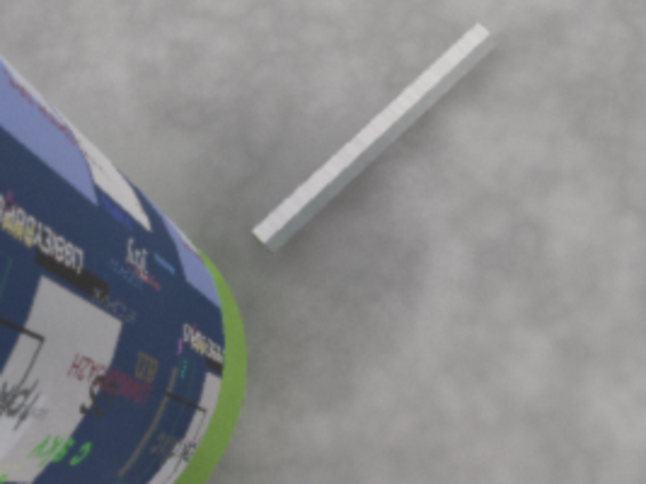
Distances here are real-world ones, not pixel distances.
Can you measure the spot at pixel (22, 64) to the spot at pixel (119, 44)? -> 20 millimetres.
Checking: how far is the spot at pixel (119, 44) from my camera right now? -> 203 millimetres.
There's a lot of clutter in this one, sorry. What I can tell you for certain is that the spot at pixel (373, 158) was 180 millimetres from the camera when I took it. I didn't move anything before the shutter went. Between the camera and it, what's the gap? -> 180 millimetres.
